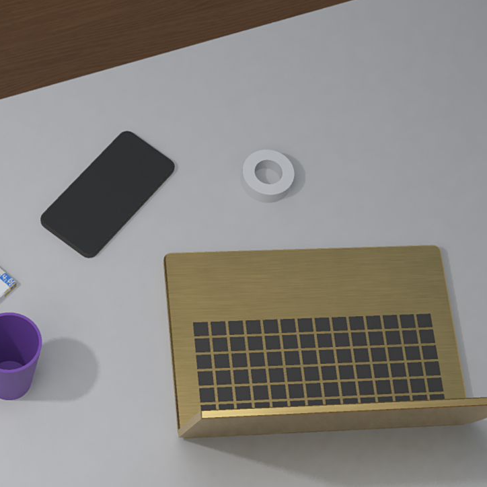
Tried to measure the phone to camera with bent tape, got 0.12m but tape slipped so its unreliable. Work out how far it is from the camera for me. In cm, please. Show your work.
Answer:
True span ~ 7.6 cm
Edges: (83, 171), (132, 216)
Apparent span = sqrt((132 - 83)**2 + (216 - 171)**2) = 67 px
Focal length ~ 1540 px
Distance = focal length * true span / apparent span = 1540 * 7.6 / 67 = 174.7 cm
